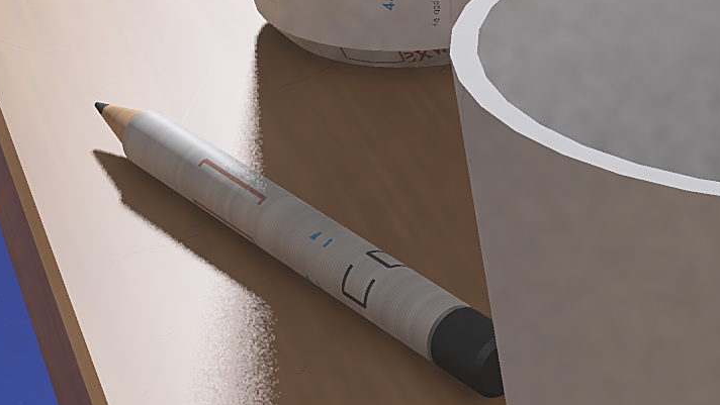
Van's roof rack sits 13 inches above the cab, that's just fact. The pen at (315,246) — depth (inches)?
17.6 inches.
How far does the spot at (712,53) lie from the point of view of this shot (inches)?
13.2 inches.
